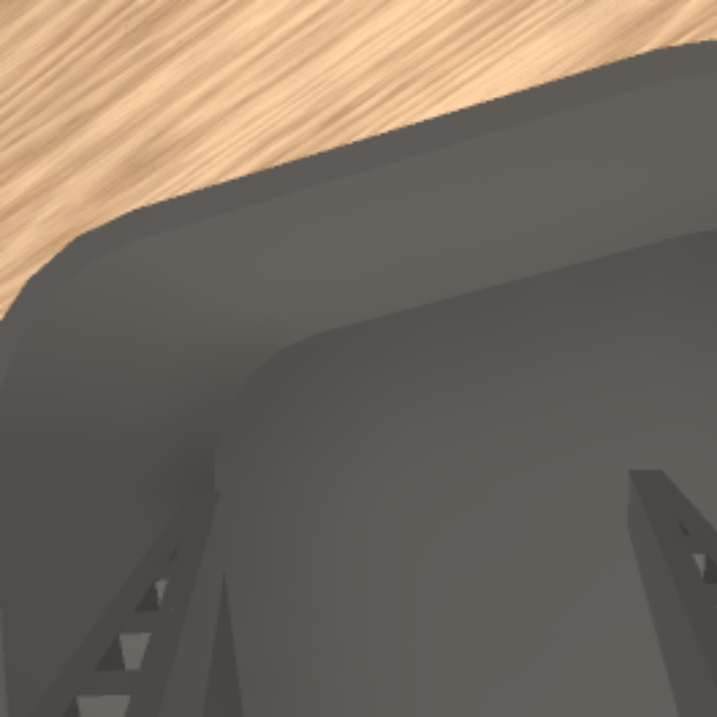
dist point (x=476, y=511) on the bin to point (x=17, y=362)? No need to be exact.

approx 4 inches

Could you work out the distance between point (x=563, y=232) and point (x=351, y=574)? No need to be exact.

The distance is about 3 inches.

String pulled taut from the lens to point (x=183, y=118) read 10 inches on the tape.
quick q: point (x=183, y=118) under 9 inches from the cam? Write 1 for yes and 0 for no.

0

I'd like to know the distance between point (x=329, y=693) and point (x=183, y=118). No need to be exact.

It comes to 5 inches.

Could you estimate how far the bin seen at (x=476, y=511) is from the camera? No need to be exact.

8 inches from the camera.

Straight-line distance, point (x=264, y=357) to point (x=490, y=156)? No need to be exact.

I get 3 inches.

